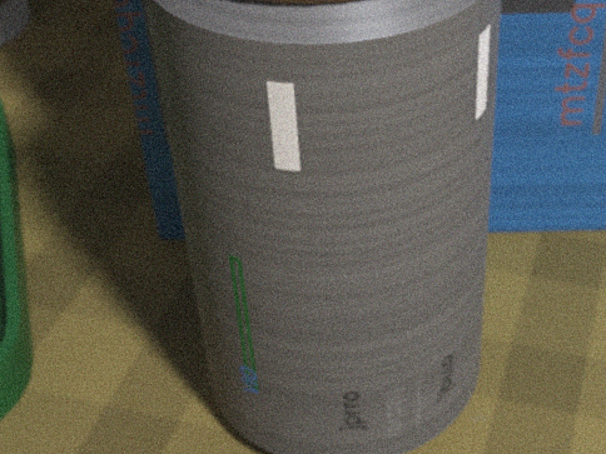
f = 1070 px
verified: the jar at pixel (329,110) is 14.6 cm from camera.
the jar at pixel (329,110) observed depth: 14.6 cm.
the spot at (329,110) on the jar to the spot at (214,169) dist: 2.3 cm.
